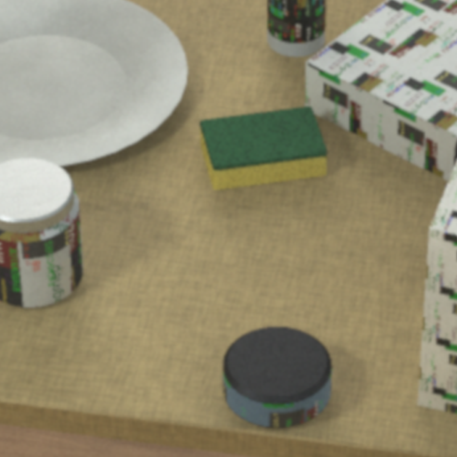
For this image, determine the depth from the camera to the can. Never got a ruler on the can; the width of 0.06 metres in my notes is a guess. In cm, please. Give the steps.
Physical size: about 8.3 cm
Opposite edges: (222, 377), (330, 377)
Size in pixels = 330 - 222 = 108 px
Focal length: about 2360 px
Distance = focal length * physical size / size in pixels = 2360 * 8.3 / 108 = 181.4 cm
